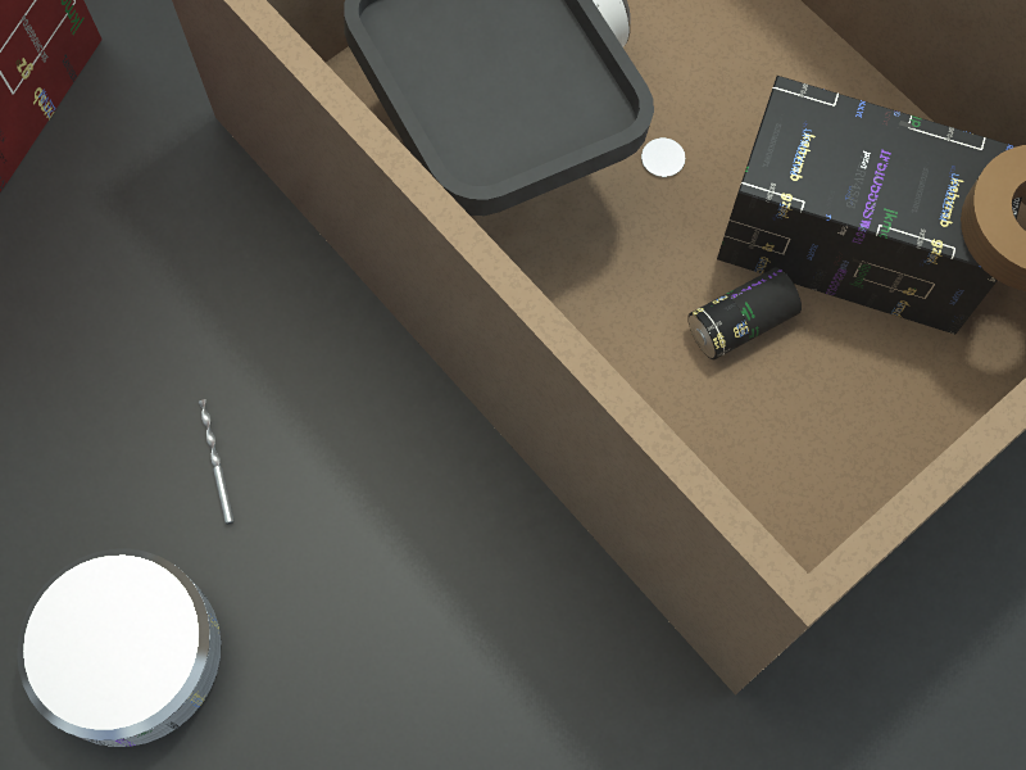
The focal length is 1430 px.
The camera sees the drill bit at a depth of 27.1 in.
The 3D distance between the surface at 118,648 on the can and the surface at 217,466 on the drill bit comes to 4 in.
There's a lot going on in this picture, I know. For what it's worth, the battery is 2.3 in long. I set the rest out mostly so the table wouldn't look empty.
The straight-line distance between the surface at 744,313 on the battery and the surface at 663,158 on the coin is 4.5 in.
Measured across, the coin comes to 0.9 in.
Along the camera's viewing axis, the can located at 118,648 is 26.3 in out.
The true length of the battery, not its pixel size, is 2.3 in.
